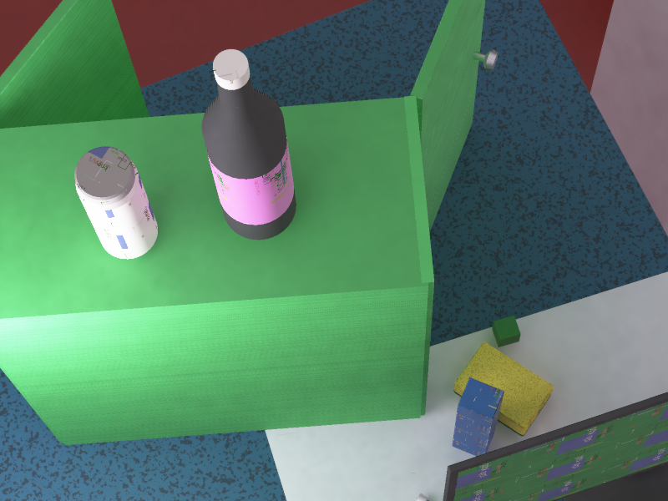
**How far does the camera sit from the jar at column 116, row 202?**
1.4 m.

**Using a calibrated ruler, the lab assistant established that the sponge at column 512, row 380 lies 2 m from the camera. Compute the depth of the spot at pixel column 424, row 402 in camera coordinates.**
2 m.

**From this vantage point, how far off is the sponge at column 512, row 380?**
2 m.

